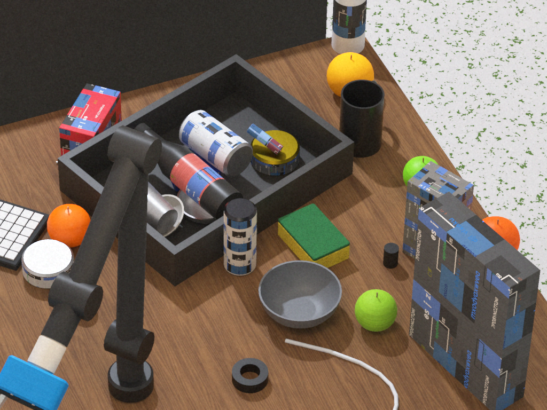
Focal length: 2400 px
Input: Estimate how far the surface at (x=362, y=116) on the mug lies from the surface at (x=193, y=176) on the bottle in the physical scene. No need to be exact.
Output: 1 ft
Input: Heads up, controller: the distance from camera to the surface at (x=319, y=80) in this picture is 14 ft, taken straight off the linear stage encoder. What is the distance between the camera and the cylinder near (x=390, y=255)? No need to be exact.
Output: 13 ft
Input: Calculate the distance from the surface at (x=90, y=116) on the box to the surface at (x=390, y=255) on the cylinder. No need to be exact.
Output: 2 ft
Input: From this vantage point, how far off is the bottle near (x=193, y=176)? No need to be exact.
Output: 13 ft
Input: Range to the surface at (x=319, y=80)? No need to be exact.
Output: 14 ft
